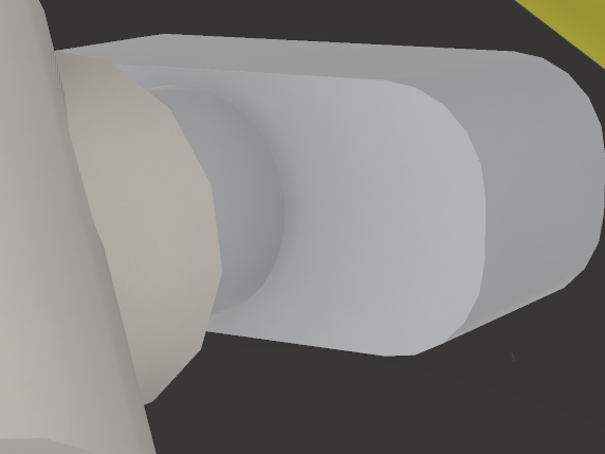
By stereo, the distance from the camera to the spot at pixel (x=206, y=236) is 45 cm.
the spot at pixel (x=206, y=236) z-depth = 45 cm
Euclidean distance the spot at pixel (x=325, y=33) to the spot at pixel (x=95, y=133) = 77 cm
